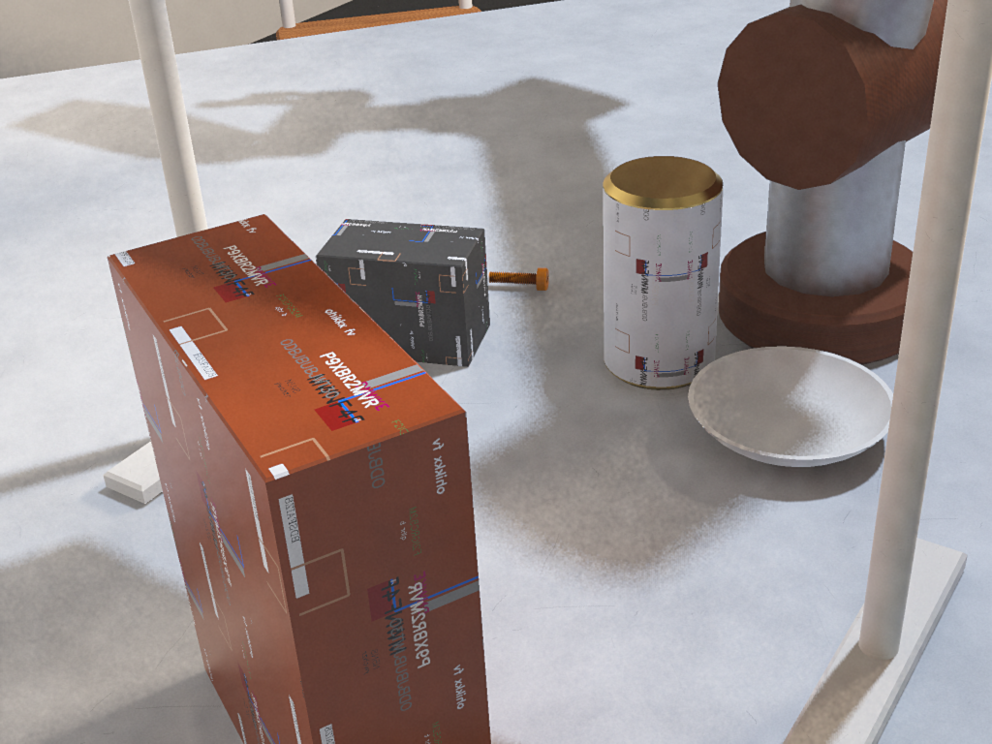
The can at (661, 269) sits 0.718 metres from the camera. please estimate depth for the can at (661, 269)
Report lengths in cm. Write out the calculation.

Depth: about 71.8 cm (from the question)
No estimate is needed, so the answer is 71.8 cm.
